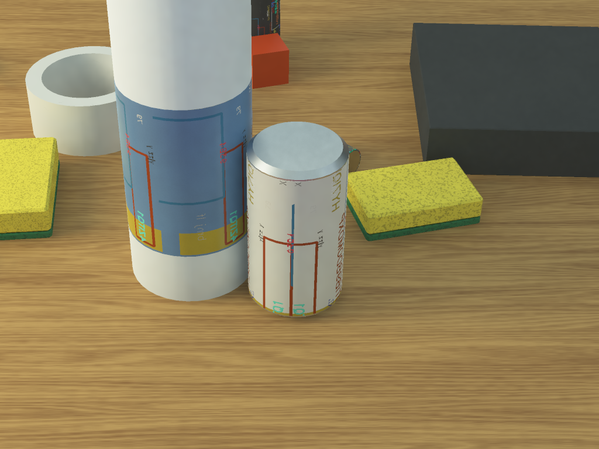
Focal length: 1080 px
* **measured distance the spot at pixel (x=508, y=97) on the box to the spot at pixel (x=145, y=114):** 35.5 centimetres
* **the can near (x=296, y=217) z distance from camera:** 68.2 centimetres
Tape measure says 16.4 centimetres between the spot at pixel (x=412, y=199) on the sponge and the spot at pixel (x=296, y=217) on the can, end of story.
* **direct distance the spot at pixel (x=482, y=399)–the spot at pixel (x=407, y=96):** 39.3 centimetres
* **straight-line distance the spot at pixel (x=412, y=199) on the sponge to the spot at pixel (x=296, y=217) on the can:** 16.4 centimetres
